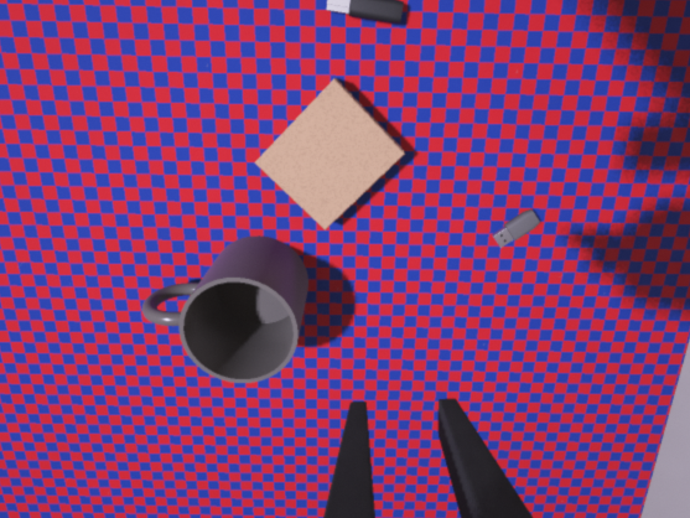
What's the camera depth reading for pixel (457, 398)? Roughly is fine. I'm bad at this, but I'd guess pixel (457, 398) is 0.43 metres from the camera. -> 0.47 metres.
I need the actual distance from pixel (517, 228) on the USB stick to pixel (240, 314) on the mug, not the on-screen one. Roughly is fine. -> 0.23 metres.
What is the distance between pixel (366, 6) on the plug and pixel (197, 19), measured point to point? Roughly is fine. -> 0.12 metres.
